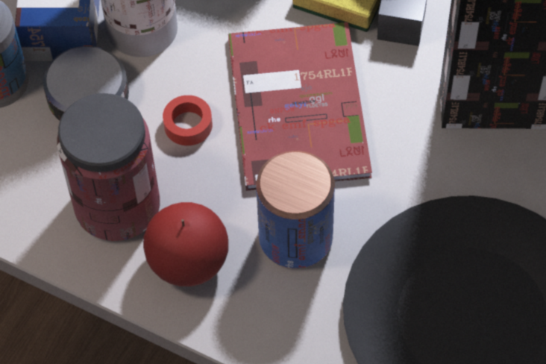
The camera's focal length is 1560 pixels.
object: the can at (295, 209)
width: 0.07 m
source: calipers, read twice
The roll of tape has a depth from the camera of 1.58 m.
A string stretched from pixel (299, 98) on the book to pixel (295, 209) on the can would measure 0.21 m.
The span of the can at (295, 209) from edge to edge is 0.07 m.
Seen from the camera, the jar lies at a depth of 1.4 m.
